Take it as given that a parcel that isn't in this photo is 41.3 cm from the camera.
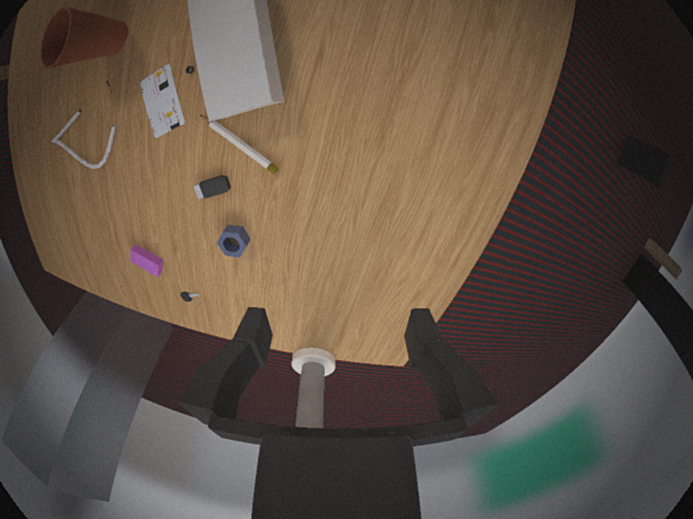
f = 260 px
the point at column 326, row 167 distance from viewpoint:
28.3 cm.
